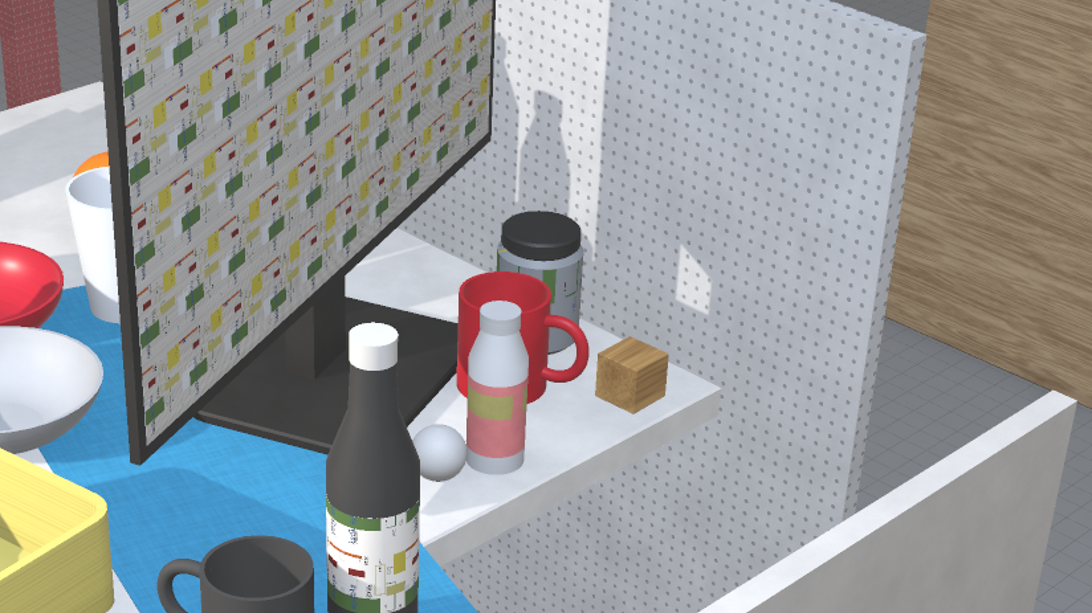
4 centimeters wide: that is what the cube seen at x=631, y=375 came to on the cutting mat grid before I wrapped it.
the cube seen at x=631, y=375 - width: 4 centimeters
